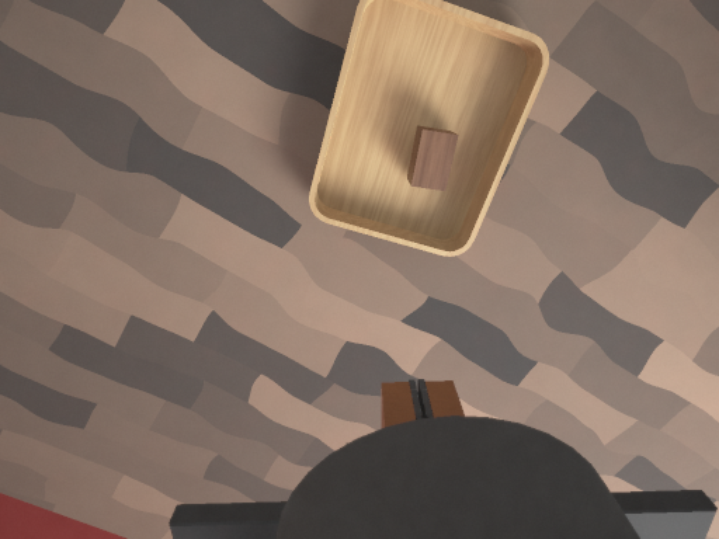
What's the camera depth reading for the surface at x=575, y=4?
Around 230 mm
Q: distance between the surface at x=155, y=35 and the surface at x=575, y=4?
Around 228 mm
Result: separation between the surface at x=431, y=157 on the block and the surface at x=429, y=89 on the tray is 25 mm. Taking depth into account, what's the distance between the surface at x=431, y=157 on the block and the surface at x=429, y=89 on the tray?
25 mm
